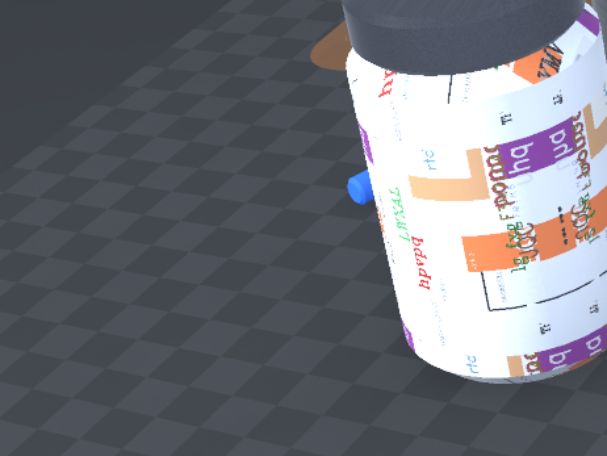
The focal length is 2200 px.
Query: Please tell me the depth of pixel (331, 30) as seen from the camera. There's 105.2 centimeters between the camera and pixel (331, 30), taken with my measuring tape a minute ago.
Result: 105.2 centimeters.
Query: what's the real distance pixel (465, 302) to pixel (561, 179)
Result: 5.5 centimeters.
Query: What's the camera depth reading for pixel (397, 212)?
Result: 73.9 centimeters.
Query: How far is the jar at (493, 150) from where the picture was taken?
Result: 70.8 centimeters.
